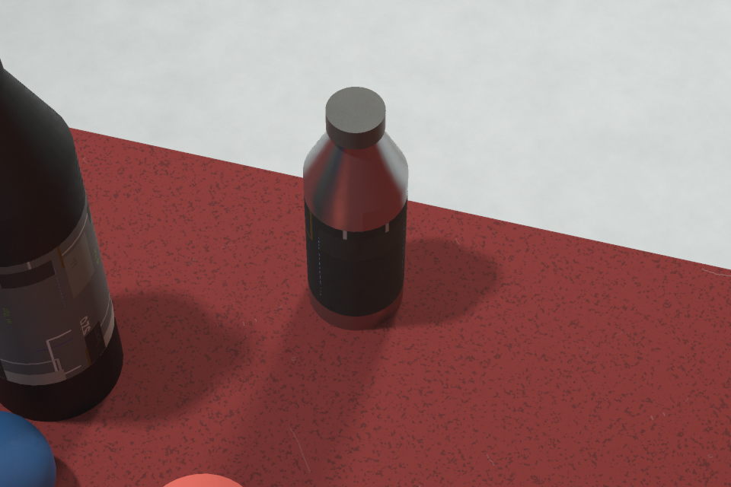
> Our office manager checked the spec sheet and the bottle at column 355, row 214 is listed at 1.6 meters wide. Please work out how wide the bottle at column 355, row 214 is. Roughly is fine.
It looks closer to 0.05 meters, so I'd double-check that 1.6 meters.
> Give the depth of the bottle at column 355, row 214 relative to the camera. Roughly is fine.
Approx. 0.8 meters
